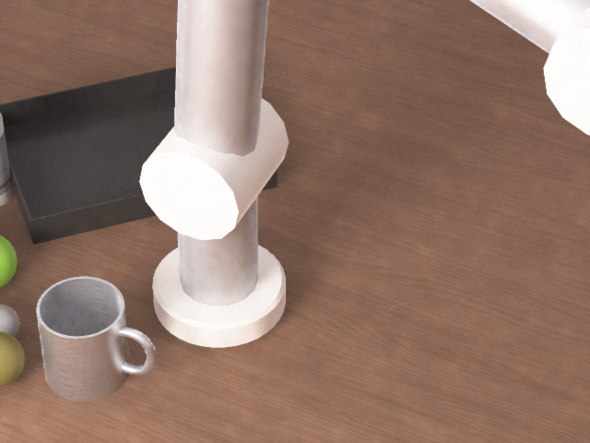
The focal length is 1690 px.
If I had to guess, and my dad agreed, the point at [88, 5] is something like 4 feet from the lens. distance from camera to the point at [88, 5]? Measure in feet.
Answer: Approx. 7.3 feet
